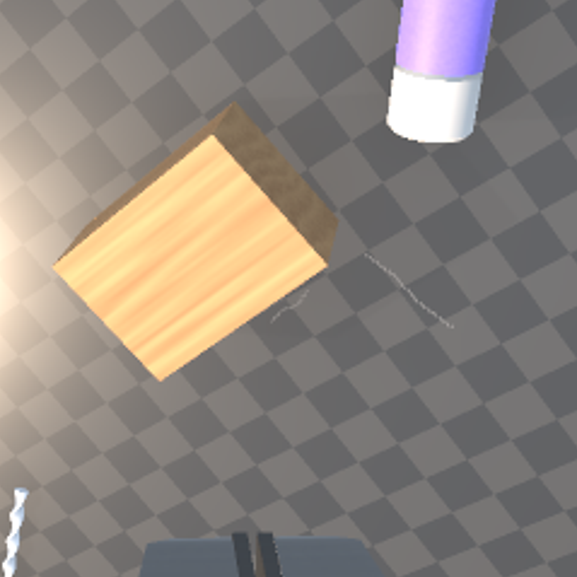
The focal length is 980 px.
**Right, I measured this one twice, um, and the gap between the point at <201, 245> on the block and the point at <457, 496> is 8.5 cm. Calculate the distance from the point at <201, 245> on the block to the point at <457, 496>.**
8.5 cm

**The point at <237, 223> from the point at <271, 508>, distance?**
8.3 cm

